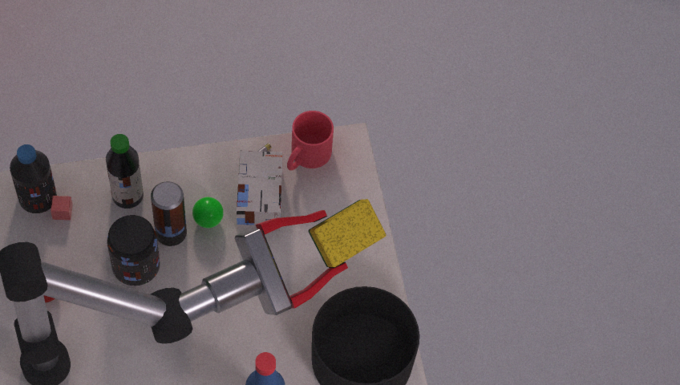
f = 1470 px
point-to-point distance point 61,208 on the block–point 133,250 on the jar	0.2 m
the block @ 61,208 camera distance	2.46 m
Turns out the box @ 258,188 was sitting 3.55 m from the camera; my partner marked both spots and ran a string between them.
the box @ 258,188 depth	3.55 m
